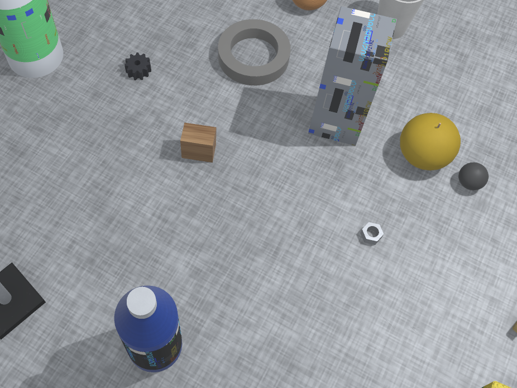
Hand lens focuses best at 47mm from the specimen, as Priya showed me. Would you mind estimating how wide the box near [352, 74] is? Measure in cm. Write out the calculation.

Depth ≈ 83.6 cm
Opposite edges: (323, 69), (378, 82)
Apparent size = √((378 − 323)² + (82 − 69)²) = 57 px
Focal length ≈ 650 px
True size = depth × apparent size / focal length = 83.6 × 57 / 650 = 7.3 cm
